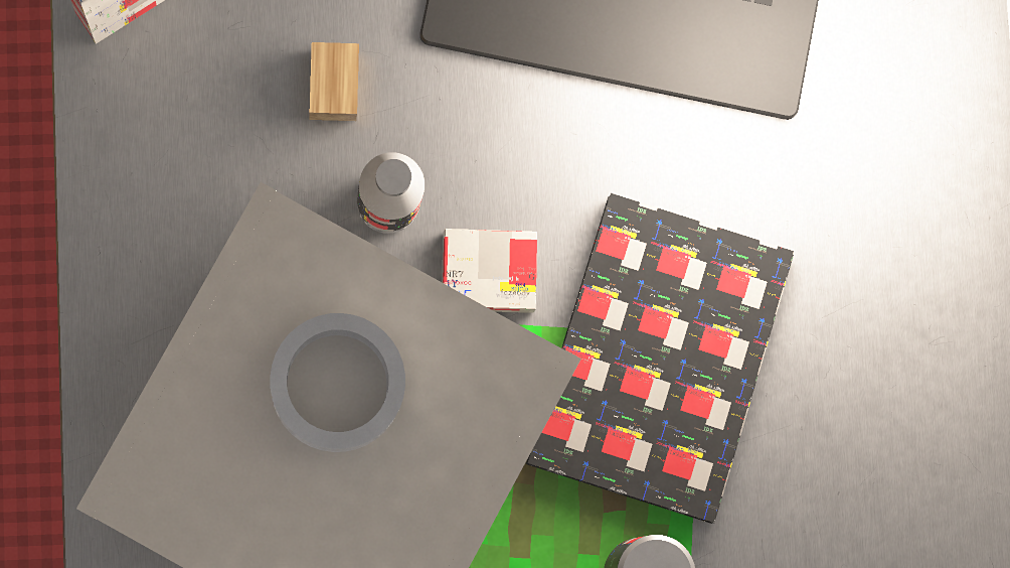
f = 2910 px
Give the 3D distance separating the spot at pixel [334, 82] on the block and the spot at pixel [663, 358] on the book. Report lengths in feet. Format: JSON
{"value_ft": 1.2}
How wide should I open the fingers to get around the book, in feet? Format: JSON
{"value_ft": 0.6}
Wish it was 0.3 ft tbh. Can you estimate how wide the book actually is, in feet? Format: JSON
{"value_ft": 0.6}
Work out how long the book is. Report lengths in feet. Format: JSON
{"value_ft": 0.8}
